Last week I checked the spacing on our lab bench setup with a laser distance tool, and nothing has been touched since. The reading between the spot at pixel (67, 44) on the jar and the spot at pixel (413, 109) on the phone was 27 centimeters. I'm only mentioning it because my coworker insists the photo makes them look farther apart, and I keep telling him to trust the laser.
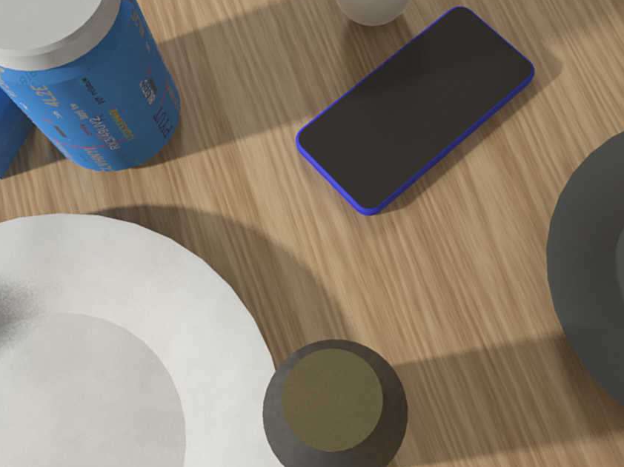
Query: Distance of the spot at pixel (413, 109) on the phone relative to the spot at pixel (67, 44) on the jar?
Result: 27 centimeters.
